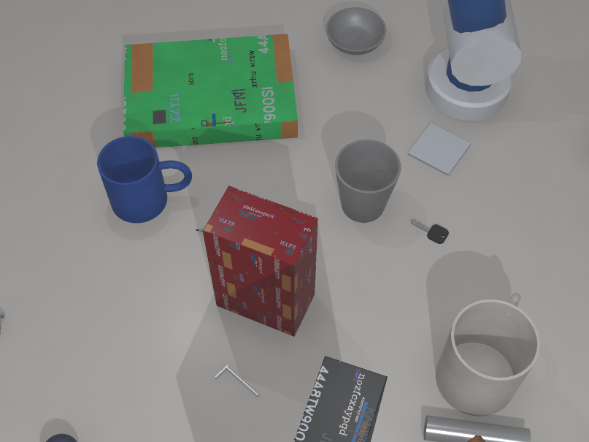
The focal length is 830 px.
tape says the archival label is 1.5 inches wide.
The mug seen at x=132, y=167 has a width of 4.1 inches.
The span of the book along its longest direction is 8.9 inches.
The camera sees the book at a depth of 43.5 inches.
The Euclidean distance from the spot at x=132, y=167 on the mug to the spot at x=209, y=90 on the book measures 6 inches.
